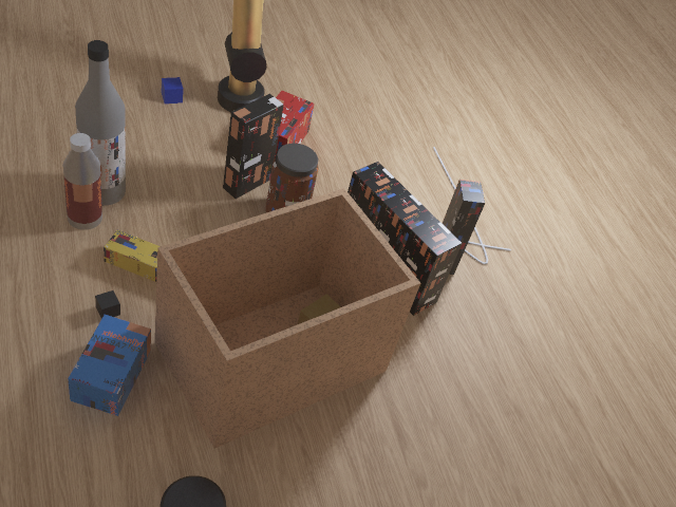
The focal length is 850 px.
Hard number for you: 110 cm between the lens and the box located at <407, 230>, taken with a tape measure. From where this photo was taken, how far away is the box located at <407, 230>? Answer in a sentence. The camera sees the box located at <407, 230> at a depth of 110 cm.
